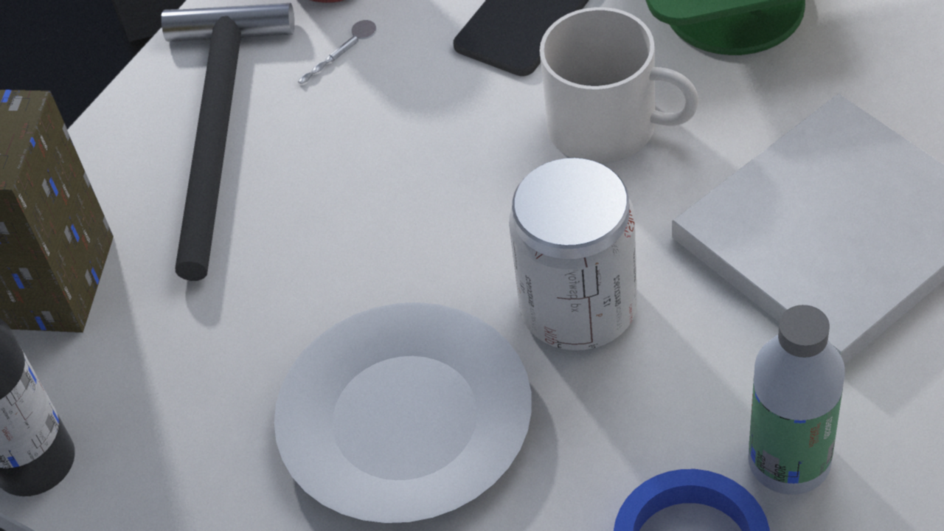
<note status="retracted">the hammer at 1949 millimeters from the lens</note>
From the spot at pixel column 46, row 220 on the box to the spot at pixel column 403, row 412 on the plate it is 287 millimeters.
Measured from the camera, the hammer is 1333 millimeters away.
